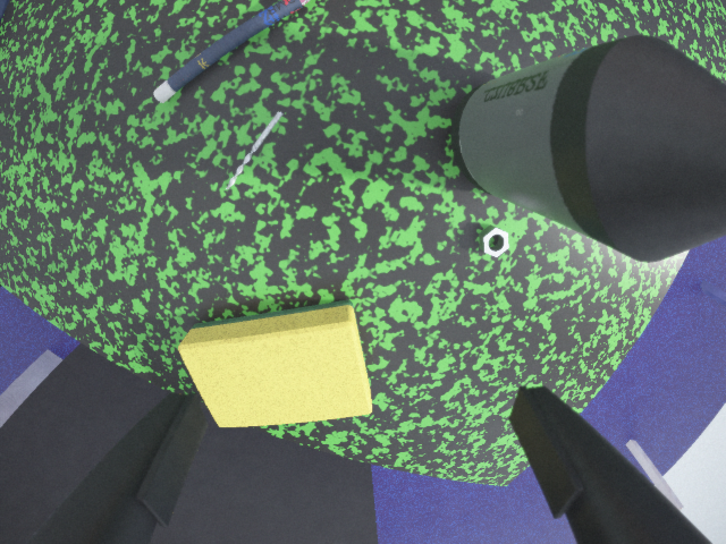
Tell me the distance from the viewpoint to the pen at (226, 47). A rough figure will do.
~14 centimetres
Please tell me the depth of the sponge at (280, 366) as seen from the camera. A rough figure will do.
~19 centimetres
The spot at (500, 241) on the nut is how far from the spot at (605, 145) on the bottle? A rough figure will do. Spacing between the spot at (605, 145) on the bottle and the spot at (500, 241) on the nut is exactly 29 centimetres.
29 centimetres
